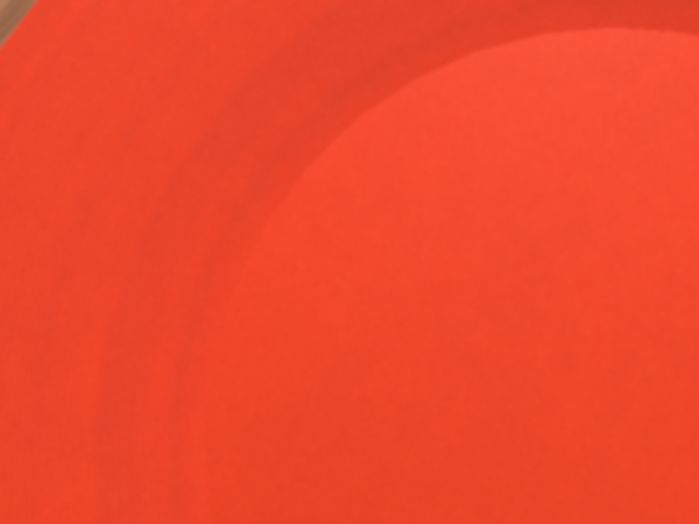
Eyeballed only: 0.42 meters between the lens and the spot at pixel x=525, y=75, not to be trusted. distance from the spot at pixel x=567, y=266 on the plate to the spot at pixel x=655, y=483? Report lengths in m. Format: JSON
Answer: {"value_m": 0.04}
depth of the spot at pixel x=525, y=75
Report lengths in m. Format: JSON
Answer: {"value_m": 0.16}
